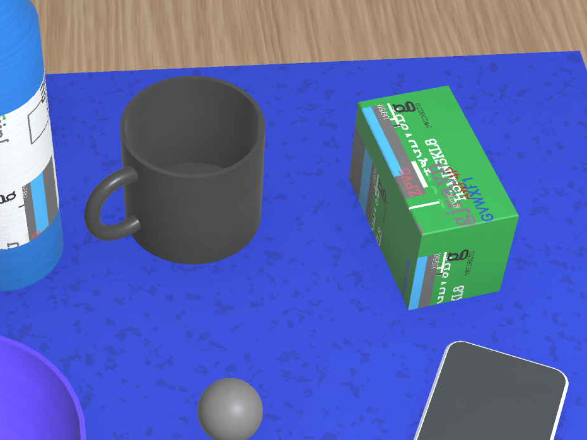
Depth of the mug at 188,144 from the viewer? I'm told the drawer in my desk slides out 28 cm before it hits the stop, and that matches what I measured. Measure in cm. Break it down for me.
Real size ≈ 9.5 cm
Edges: (121, 147), (262, 191)
Size in the image = √((262 - 121)² + (191 - 147)²) = 148 px
Focal length ≈ 1430 px
Distance = focal length × real size / size in the image = 1430 × 9.5 / 148 = 91.8 cm
